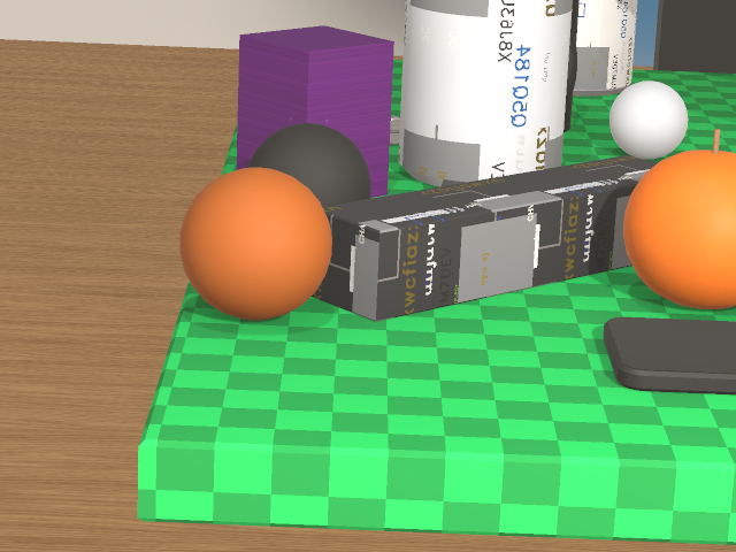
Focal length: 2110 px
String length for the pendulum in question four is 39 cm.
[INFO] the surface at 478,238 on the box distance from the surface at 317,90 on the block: 16 cm.
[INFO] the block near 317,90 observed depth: 101 cm.
